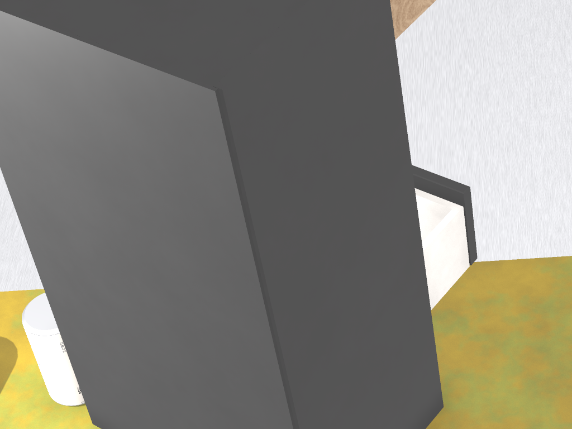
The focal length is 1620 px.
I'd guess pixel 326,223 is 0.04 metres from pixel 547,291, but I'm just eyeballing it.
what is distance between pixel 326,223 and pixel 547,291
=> 0.49 metres
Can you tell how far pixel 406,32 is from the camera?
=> 3.44 metres
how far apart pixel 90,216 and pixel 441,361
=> 0.48 metres
